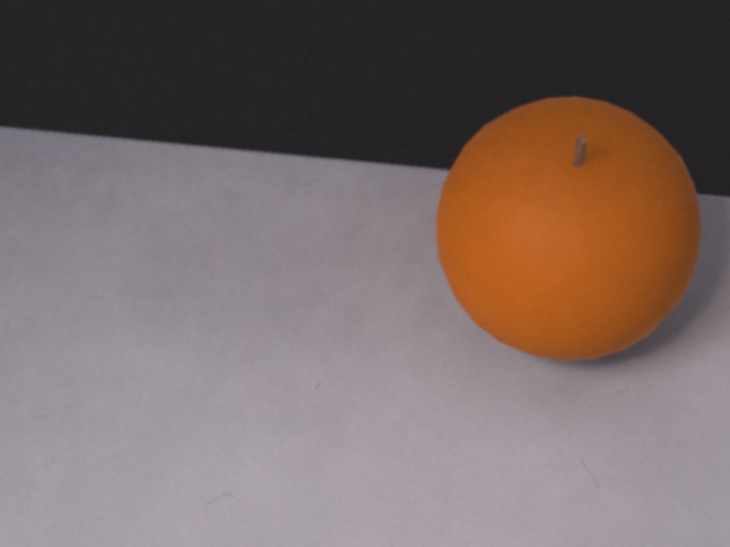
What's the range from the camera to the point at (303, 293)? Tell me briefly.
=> Along the camera's viewing axis, the point at (303, 293) is 0.634 m out.
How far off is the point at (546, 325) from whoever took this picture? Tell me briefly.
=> Along the camera's viewing axis, the point at (546, 325) is 0.588 m out.
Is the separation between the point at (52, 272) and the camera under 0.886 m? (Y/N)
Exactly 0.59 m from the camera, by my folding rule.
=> Y
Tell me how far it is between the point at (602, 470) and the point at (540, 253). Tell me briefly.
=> The 3D distance between the point at (602, 470) and the point at (540, 253) comes to 0.059 m.
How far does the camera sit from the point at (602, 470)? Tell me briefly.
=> The camera is separated from the point at (602, 470) by 0.565 m.
